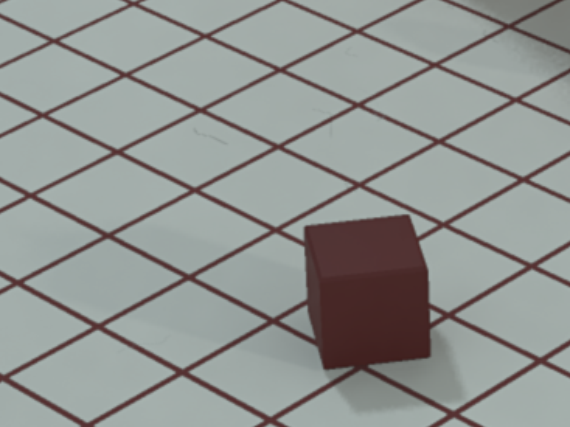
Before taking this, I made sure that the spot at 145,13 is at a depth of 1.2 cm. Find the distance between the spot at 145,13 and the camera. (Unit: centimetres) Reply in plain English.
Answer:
Roughly 111.3 cm. The 1.2 cm figure must have the wrong number or unit.
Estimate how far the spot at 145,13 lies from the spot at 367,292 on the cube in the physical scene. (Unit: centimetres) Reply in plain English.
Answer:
Straight line: 22.9 cm.
